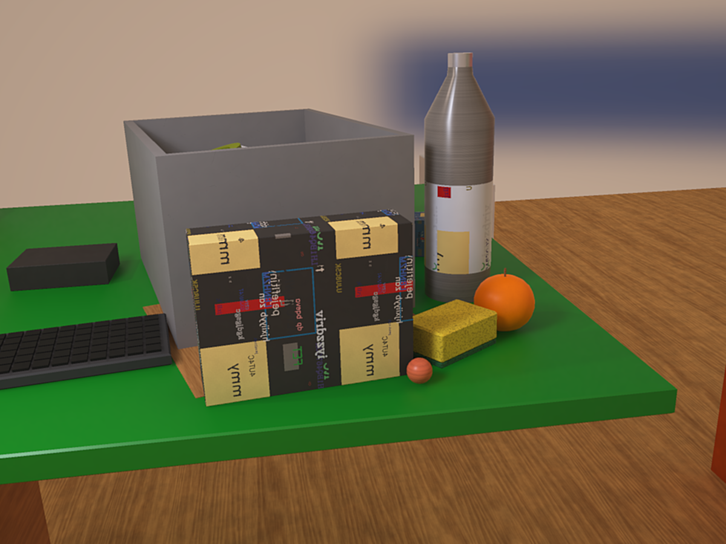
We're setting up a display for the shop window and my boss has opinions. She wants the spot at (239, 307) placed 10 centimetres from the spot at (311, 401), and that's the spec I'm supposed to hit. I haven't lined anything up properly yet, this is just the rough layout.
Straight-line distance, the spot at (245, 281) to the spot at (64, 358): 25 centimetres.
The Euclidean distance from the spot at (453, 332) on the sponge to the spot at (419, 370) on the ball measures 7 centimetres.
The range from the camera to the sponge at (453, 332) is 75 centimetres.
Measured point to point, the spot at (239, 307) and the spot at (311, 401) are 12 centimetres apart.
